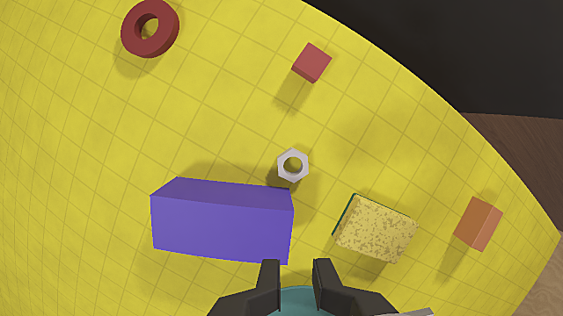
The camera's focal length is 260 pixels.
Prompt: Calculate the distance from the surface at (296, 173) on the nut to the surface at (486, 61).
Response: About 719 mm

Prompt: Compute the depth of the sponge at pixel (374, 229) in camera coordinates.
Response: About 279 mm

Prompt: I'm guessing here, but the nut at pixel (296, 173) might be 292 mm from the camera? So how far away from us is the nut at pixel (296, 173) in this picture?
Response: About 282 mm

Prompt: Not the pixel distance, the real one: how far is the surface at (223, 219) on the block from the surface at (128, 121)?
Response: About 173 mm

